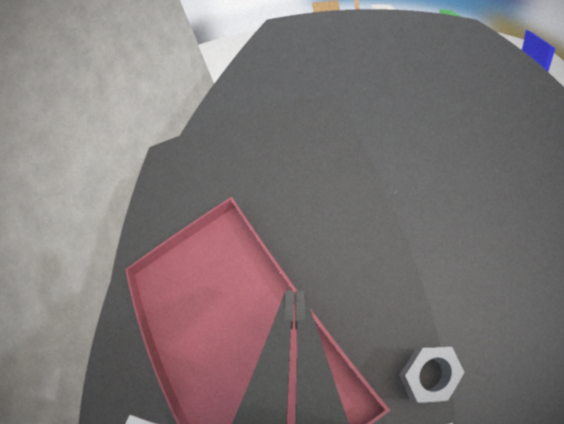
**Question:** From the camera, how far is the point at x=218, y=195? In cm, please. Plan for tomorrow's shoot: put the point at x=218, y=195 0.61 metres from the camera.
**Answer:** Depth: 28.4 cm.

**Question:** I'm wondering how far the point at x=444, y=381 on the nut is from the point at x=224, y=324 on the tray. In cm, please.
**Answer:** Roughly 17.8 cm.

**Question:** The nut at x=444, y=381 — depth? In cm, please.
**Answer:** 12.2 cm, roughly.

